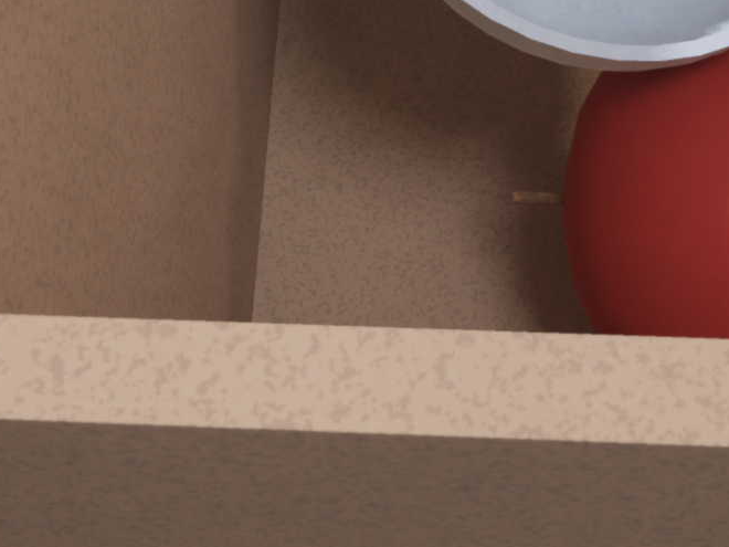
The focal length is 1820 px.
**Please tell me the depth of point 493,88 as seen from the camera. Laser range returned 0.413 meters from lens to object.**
0.413 meters

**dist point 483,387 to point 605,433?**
0.012 meters

